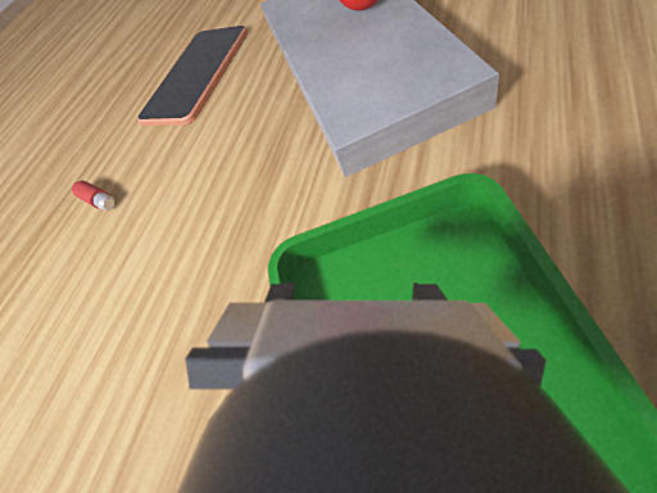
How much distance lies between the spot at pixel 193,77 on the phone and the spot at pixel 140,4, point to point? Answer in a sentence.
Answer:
That's roughly 301 millimeters.
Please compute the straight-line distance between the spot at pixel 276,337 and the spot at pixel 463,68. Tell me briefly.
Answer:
Somewhere around 238 millimeters.
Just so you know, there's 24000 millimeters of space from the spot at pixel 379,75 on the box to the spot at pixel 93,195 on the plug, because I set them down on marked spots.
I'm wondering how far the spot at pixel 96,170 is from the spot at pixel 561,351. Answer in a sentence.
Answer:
My estimate is 400 millimeters.
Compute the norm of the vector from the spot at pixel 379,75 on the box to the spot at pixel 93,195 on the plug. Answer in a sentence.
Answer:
Roughly 252 millimeters. The 24000 millimeters figure must have the wrong number or unit.
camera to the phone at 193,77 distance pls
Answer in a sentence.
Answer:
The camera is 377 millimeters from the phone at 193,77.
